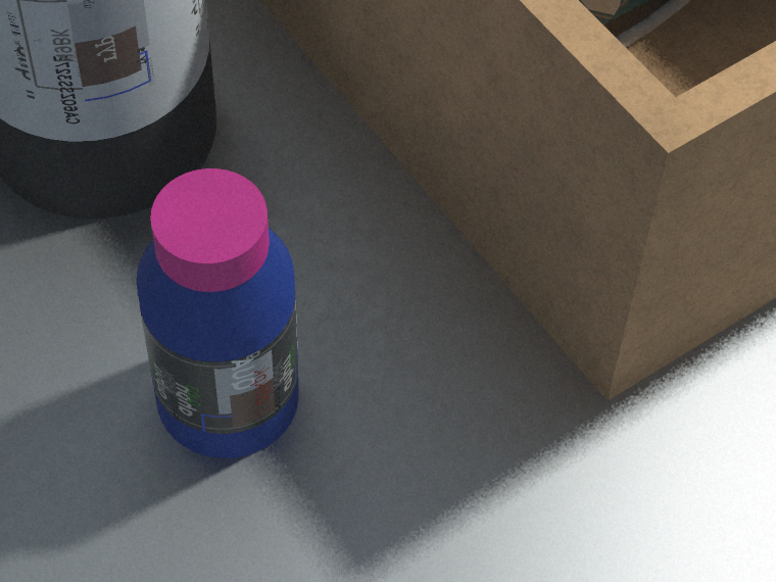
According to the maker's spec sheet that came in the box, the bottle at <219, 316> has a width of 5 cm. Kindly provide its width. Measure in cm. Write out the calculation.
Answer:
Actual size ≈ 5.0 cm (your figure)
There's nothing to calculate: the width is 5.0 cm.
